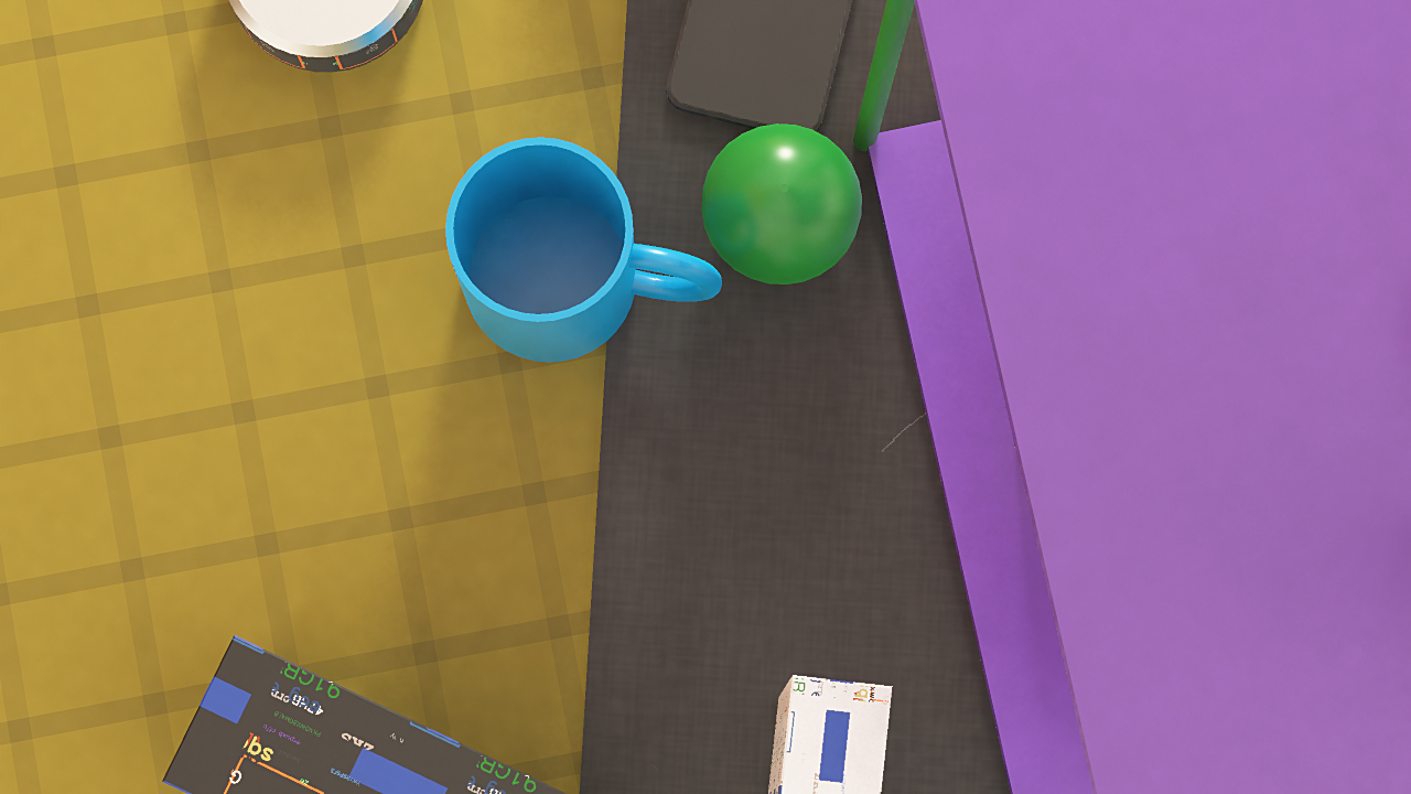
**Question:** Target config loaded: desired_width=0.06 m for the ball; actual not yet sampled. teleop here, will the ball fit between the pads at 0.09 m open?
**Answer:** Yep

